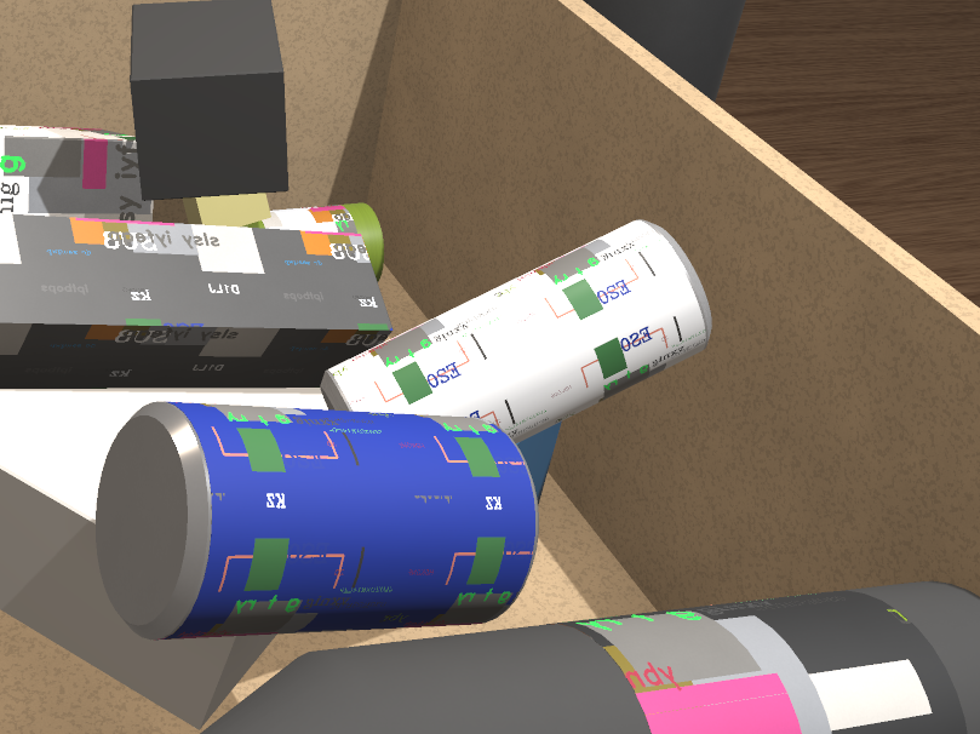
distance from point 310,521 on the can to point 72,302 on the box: 137 mm
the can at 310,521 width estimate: 64 mm
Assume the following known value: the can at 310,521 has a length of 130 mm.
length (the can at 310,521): 130 mm
